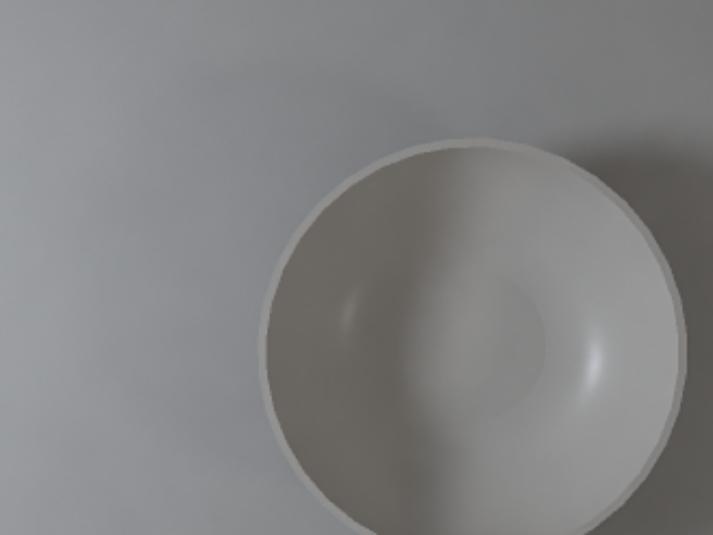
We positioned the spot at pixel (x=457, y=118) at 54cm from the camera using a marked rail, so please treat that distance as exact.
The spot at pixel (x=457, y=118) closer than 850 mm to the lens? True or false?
True
